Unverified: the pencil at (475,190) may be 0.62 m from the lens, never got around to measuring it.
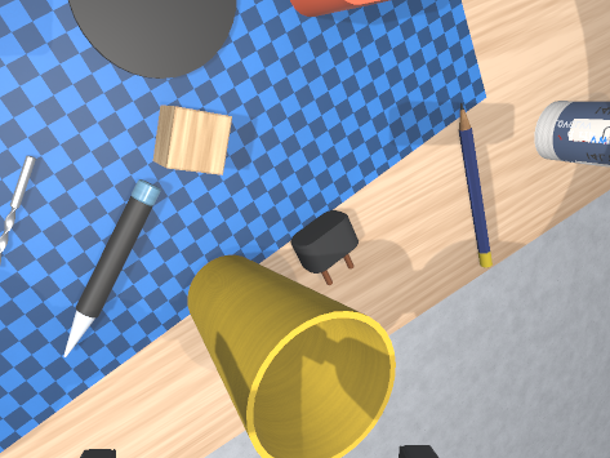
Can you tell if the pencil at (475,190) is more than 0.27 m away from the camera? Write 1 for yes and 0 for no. 1
